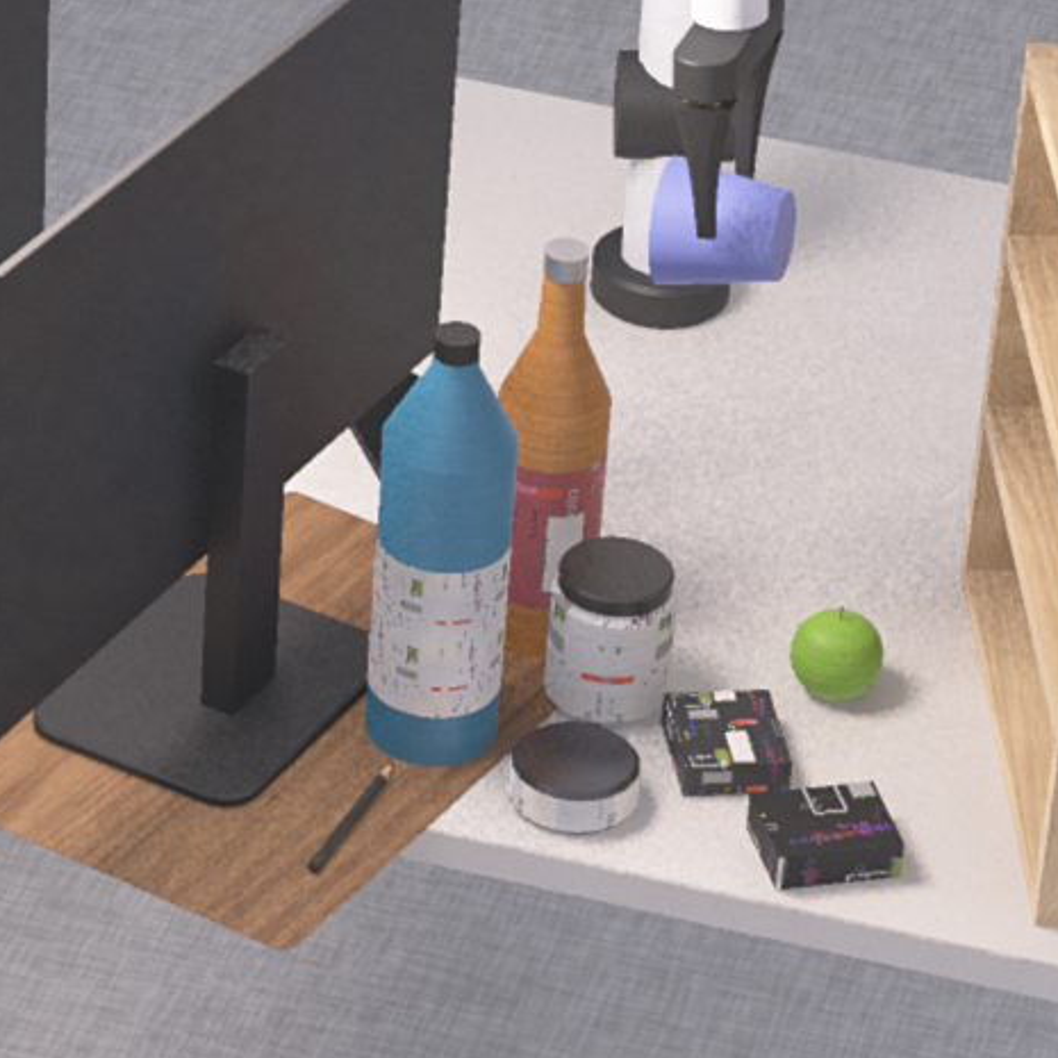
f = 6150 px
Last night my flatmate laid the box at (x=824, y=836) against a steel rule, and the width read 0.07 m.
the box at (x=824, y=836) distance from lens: 2.97 m
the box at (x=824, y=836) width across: 0.07 m
